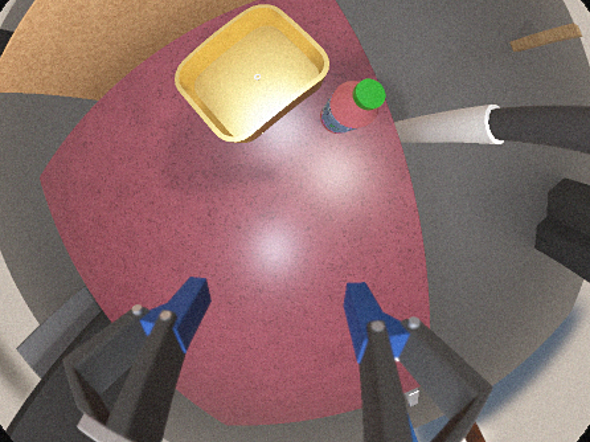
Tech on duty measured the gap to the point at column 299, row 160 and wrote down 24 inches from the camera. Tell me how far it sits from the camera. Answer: 24 inches
